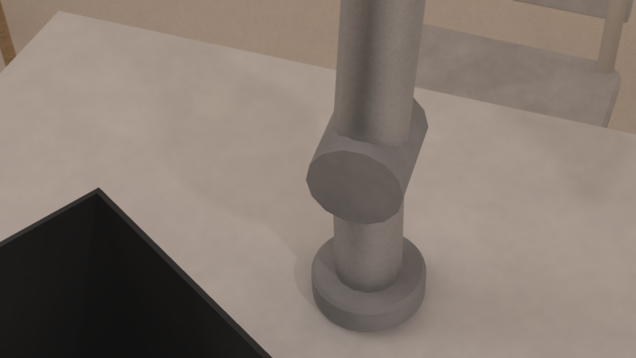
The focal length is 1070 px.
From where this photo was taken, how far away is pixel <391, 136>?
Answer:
902 mm
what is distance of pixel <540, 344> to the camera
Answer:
1031 mm
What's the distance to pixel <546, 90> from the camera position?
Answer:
1688 mm
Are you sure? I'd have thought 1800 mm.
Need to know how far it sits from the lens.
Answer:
1688 mm
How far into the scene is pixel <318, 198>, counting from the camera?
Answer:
945 mm
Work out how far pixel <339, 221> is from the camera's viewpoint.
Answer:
989 mm
